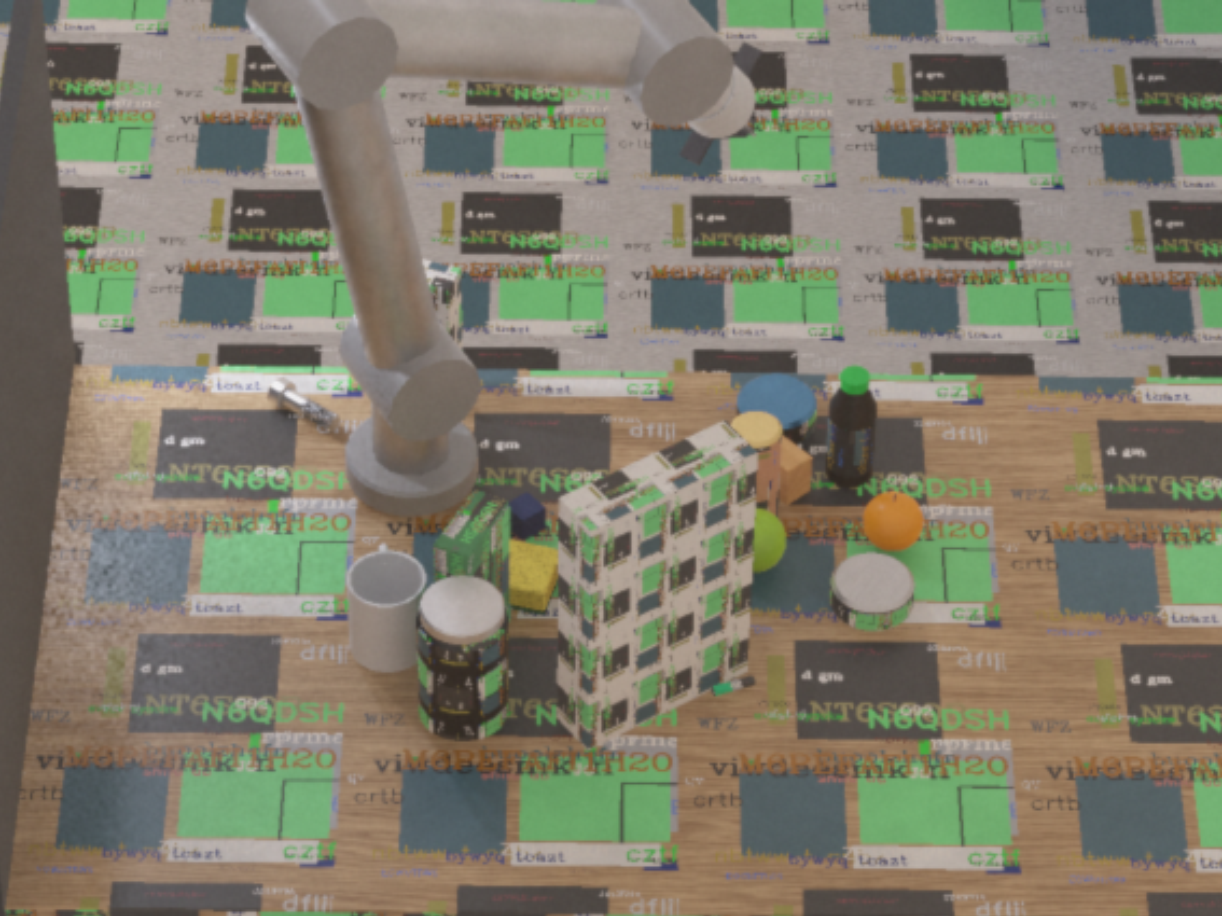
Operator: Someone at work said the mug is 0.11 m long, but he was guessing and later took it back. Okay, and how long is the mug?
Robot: Around 0.12 m, longest side.
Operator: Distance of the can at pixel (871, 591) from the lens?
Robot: The can at pixel (871, 591) sits about 4.67 m away.
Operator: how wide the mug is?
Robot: 0.07 m wide.
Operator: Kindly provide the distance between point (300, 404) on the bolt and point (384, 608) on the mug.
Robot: Estimated: 0.39 m.
